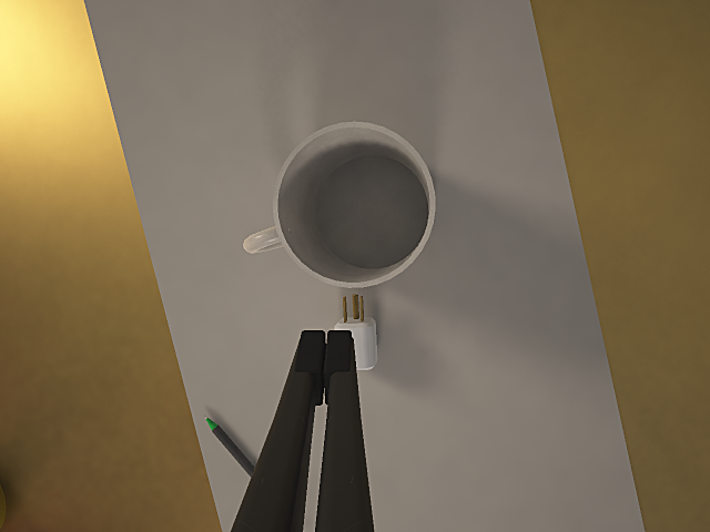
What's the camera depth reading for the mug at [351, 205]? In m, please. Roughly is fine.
0.33 metres.
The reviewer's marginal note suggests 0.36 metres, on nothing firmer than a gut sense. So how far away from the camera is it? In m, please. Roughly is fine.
0.33 metres.
